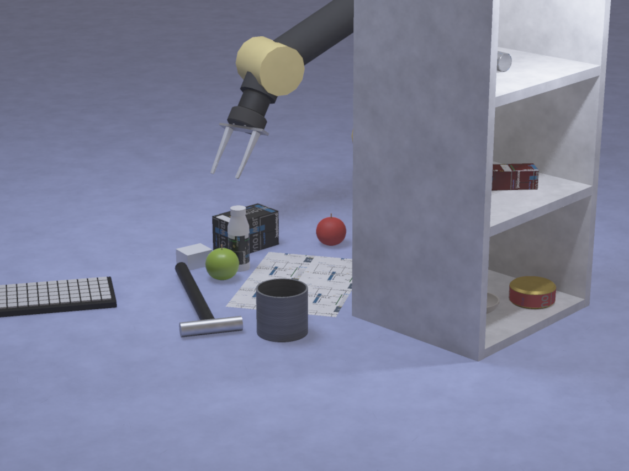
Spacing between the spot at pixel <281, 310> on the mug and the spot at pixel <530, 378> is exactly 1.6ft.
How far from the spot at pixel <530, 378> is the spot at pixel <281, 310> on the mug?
1.6ft.
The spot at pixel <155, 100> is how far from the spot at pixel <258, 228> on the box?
4.7ft.
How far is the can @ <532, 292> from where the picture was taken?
9.2ft.
